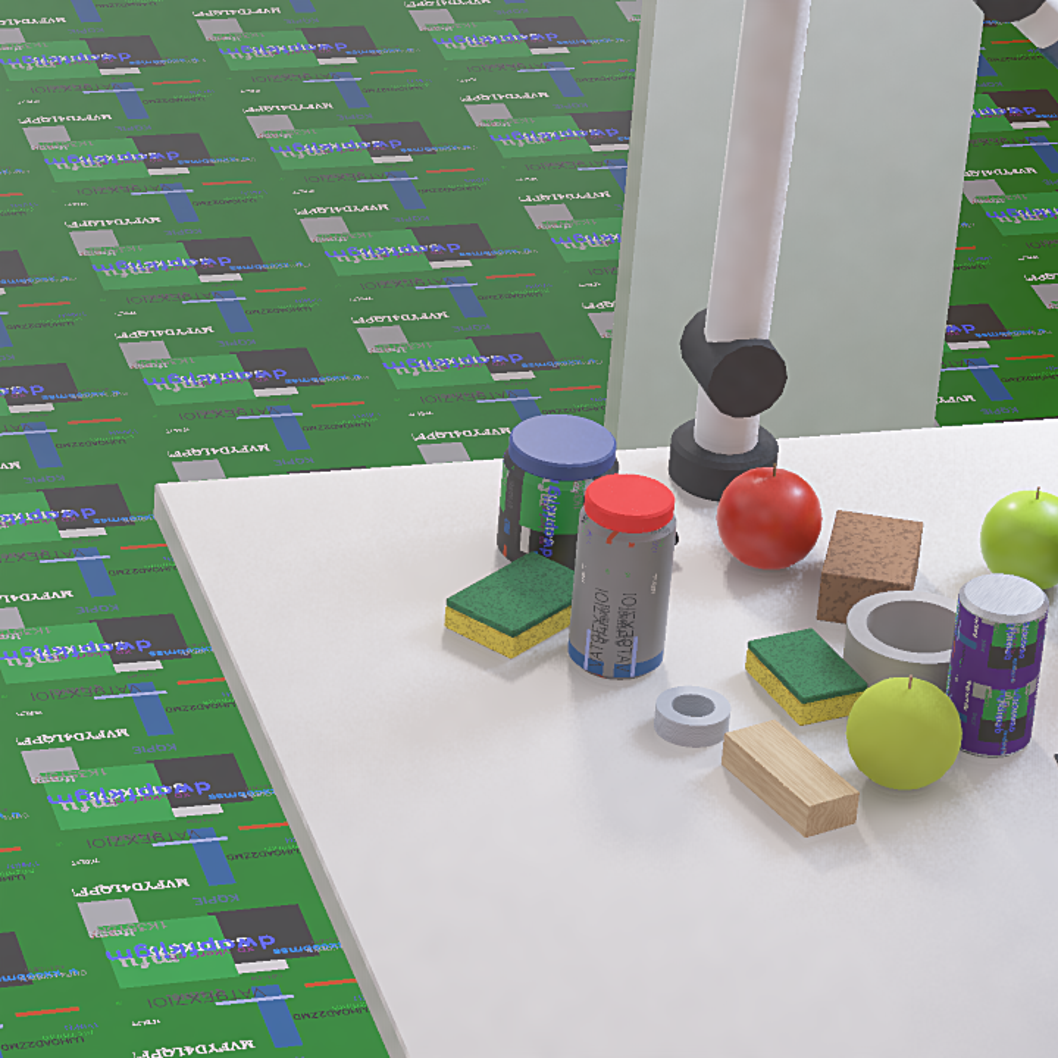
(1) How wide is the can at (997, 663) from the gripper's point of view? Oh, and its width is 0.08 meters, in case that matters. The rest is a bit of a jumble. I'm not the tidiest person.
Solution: 0.08 meters.
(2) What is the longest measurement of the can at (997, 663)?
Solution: 0.17 meters.
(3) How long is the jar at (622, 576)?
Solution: 0.19 meters.
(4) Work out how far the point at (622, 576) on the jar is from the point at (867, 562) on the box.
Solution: 0.29 meters.
